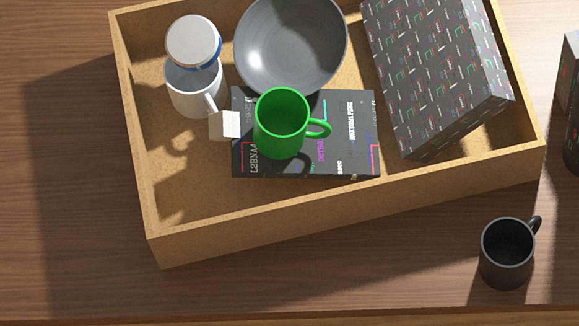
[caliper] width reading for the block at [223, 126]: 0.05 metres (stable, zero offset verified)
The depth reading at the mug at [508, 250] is 2.17 metres.
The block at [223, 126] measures 0.05 metres across.
